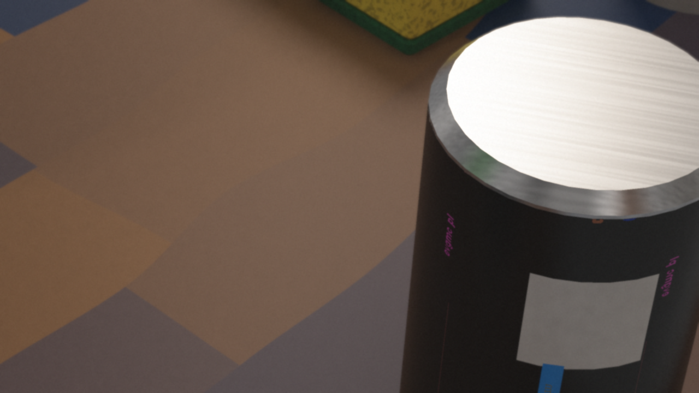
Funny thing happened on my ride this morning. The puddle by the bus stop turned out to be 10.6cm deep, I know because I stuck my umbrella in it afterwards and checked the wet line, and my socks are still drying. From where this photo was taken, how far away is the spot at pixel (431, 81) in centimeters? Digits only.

60.6

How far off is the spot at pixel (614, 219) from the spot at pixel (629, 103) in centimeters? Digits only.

3.7

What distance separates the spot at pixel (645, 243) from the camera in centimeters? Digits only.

40.3

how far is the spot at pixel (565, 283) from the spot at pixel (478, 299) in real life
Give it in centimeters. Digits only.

2.4

